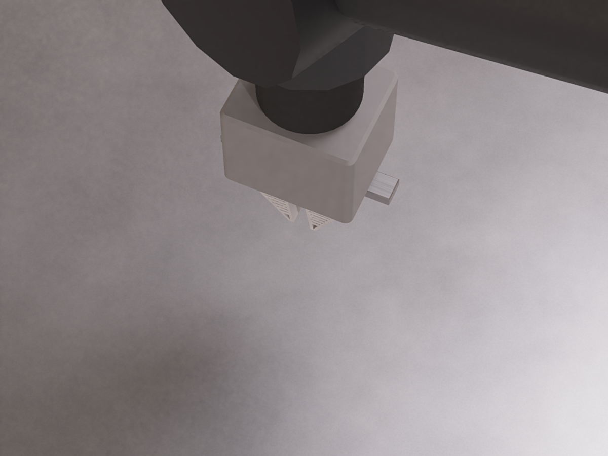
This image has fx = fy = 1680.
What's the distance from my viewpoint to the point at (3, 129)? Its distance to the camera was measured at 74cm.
74cm.
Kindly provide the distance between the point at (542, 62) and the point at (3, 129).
Around 37.8cm.
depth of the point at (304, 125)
Around 55.7cm.
